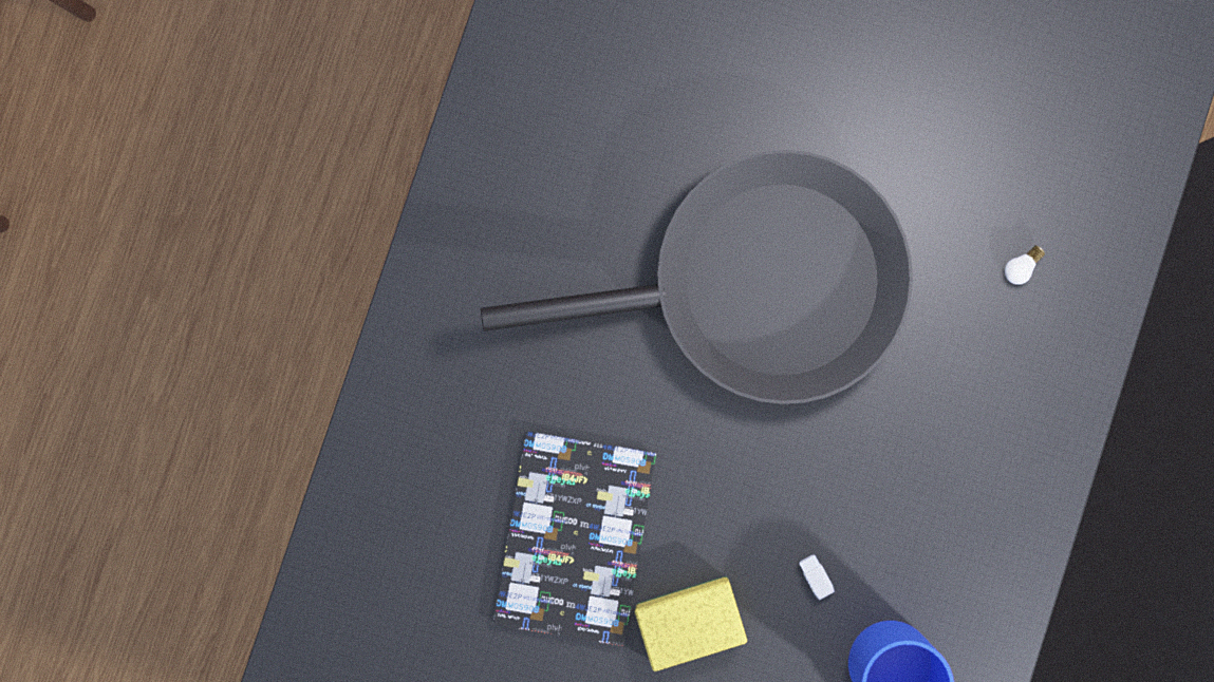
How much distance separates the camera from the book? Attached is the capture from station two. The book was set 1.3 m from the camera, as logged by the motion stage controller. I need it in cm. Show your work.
Distance = 130.0 cm, as given
So the depth is 130.0 cm.
